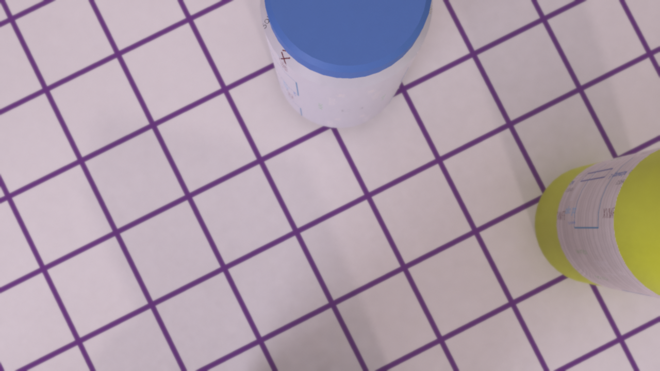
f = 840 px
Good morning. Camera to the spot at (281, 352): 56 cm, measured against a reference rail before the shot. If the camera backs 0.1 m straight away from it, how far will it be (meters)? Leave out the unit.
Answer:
0.66
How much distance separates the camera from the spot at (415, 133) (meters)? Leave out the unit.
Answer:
0.568
